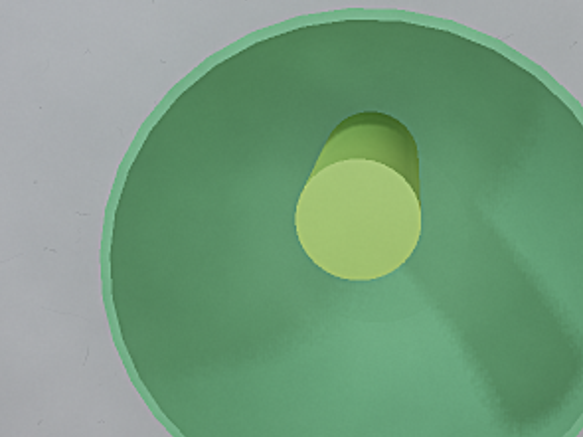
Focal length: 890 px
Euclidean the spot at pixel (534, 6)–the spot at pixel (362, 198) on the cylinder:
10.8 cm.
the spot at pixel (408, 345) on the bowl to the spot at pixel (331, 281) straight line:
3.6 cm.
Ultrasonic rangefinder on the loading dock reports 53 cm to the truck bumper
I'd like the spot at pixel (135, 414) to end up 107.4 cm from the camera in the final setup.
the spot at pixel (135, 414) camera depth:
34.3 cm.
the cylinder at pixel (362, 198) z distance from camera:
22.2 cm.
